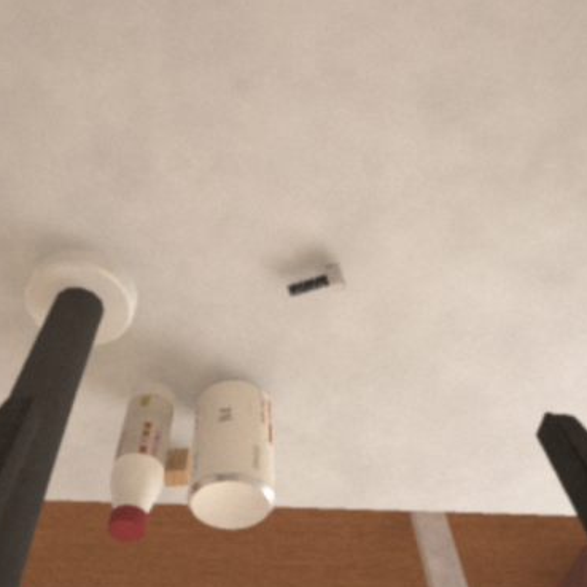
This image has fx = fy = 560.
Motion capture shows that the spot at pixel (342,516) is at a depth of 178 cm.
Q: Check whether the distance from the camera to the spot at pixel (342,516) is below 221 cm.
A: Yes.
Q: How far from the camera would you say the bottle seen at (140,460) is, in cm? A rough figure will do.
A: That's 36 cm.
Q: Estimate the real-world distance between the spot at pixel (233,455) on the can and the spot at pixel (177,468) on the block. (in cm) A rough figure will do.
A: It comes to 10 cm.
